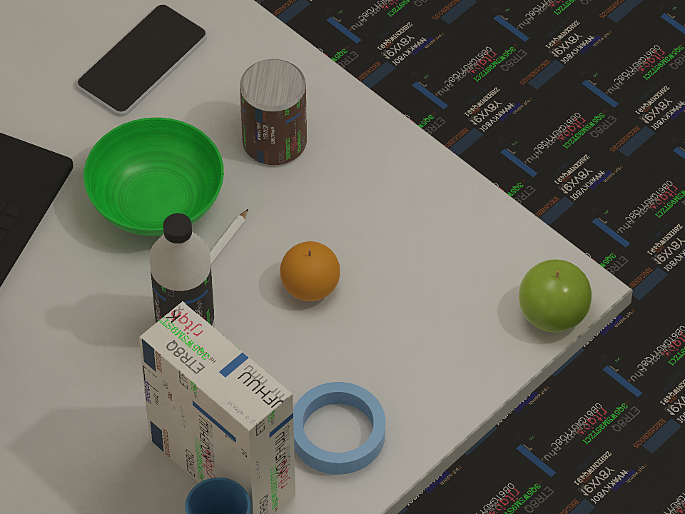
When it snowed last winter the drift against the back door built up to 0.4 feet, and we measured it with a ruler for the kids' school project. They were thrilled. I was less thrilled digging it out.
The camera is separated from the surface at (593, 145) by 14.6 feet.
